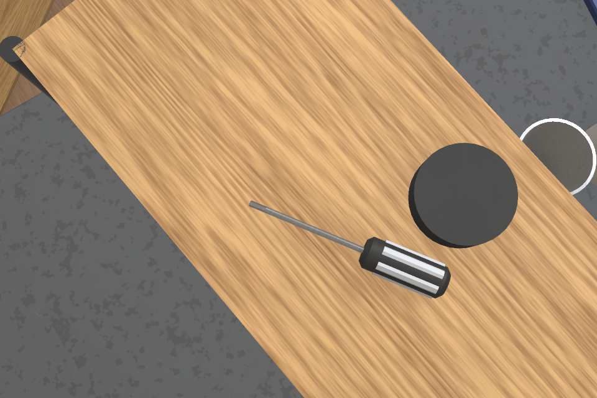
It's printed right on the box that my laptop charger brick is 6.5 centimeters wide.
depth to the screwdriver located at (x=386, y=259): 38.3 centimeters.
